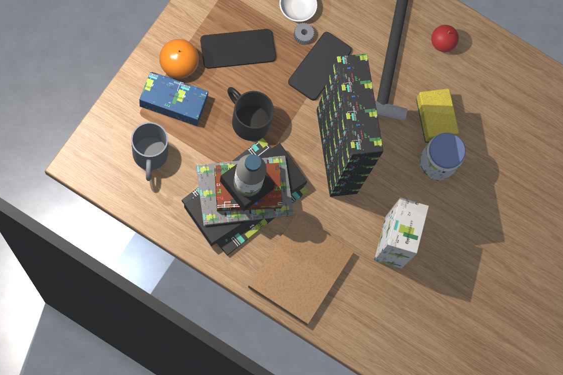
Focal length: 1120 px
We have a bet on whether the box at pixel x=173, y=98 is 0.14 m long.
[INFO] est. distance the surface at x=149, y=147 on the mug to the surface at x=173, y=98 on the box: 0.11 m
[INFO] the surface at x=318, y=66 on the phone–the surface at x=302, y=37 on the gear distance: 0.07 m
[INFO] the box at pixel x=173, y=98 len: 0.13 m
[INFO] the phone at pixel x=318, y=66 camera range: 2.42 m
